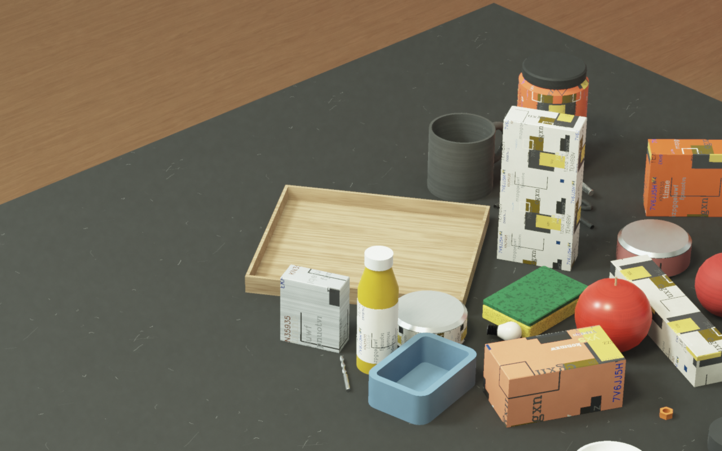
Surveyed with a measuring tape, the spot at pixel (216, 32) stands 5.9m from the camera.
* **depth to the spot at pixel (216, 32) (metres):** 5.9
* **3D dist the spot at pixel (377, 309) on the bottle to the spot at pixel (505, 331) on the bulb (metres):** 0.2
